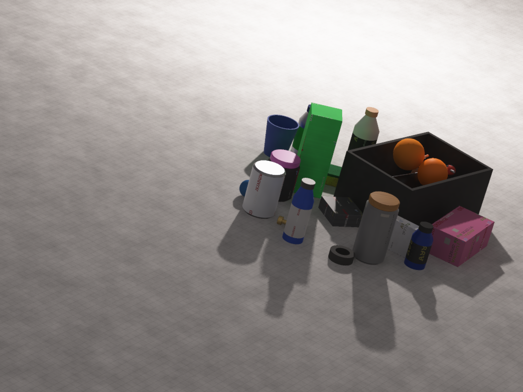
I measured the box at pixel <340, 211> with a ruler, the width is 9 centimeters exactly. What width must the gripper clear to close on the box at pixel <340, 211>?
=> 9 centimeters
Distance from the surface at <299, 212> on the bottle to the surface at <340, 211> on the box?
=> 18 centimeters
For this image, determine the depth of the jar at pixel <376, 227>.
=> 424 centimeters
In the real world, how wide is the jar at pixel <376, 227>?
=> 7 centimeters
